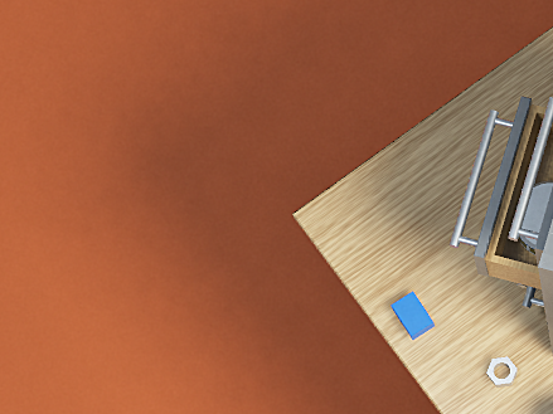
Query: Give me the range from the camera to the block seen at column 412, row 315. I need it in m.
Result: 3.02
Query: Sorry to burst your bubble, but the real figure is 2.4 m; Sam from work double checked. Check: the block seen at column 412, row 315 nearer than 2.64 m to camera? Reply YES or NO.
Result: YES
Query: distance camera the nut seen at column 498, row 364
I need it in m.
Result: 2.38
